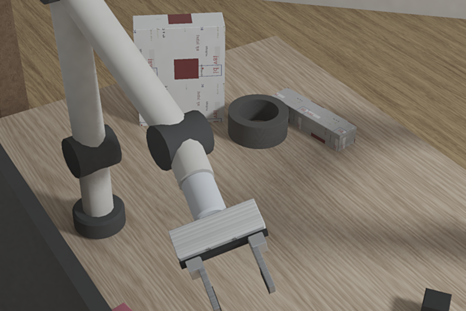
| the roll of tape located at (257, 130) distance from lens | 1.38 m |
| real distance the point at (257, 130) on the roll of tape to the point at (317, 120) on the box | 0.12 m |
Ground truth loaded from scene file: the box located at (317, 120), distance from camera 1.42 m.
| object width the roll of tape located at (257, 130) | 0.11 m |
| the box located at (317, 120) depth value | 1.42 m |
